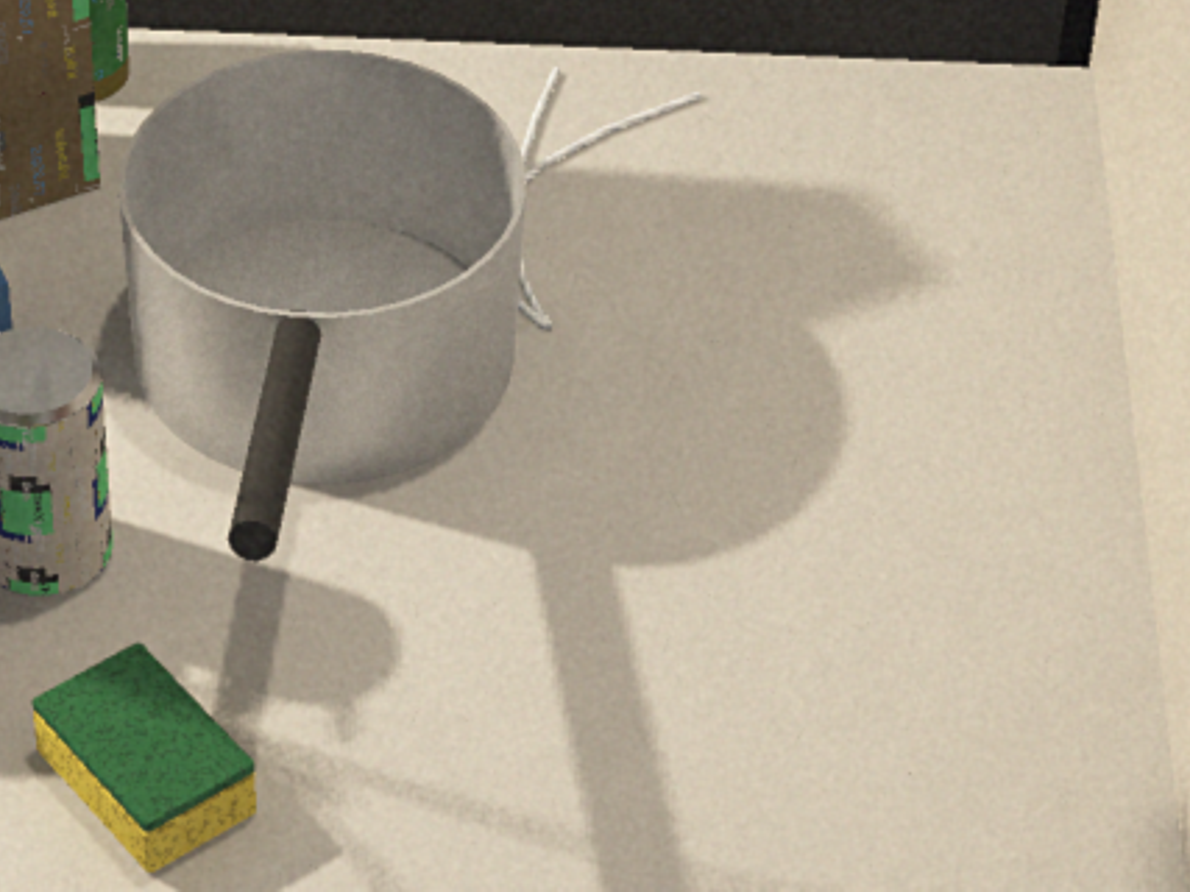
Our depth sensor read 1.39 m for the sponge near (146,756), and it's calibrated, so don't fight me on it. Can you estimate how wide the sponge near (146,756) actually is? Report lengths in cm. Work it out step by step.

Depth = 139.0 cm, as given
Endpoints: (89, 804), (199, 706)
Apparent span = √((199 − 89)² + (804 − 706)²) = 147 px
Focal length ≈ 3830 px
Actual span = depth × apparent span ÷ focal length = 139.0 × 147 ÷ 3830 = 5.3 cm
